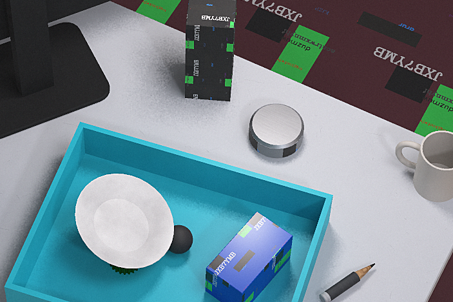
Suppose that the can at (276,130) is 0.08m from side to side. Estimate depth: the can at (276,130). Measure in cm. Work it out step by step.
Real span ≈ 8.0 cm, as given
Opposite edges: (249, 130), (303, 130)
Apparent span = 303 - 249 = 54 px
Focal length ≈ 1570 px
Depth = focal length × real span / apparent span = 1570 × 8.0 / 54 = 232.6 cm
